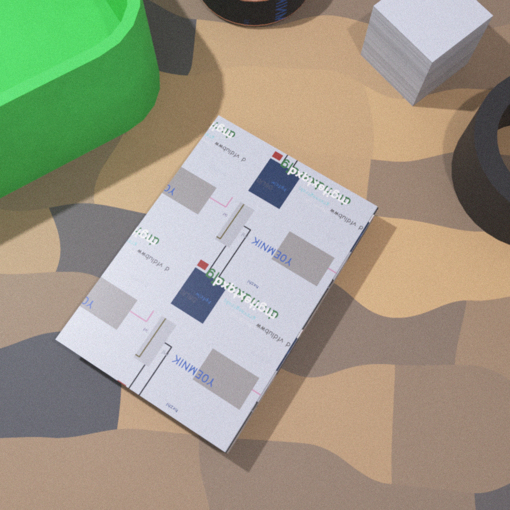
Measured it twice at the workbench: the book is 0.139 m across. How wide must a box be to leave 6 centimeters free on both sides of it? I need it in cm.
25.9

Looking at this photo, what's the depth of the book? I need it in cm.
47.3

